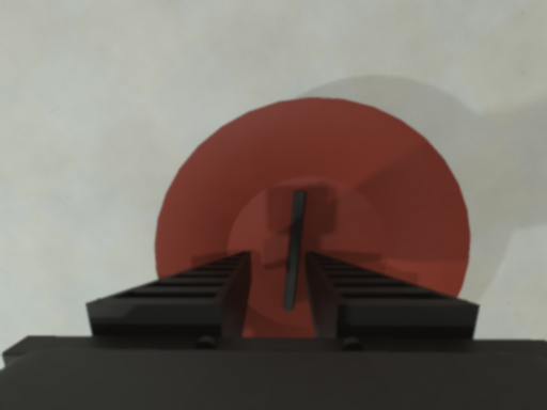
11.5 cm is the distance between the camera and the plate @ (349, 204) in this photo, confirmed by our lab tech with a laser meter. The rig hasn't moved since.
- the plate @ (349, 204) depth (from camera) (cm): 11.5
